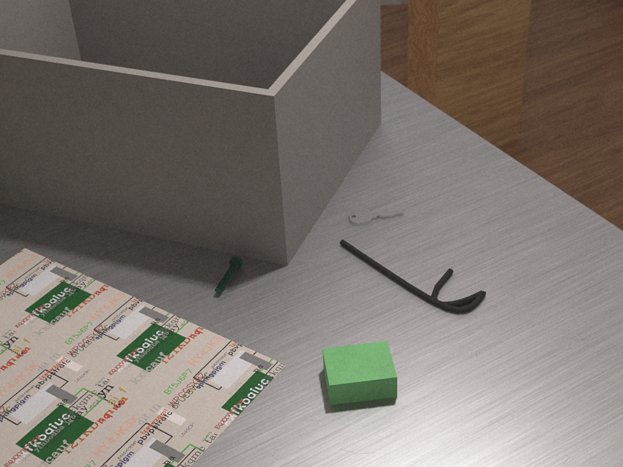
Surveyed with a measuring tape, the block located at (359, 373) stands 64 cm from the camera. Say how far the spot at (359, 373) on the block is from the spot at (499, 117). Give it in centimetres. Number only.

173.5

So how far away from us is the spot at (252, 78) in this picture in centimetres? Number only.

95.2

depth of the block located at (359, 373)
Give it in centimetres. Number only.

64

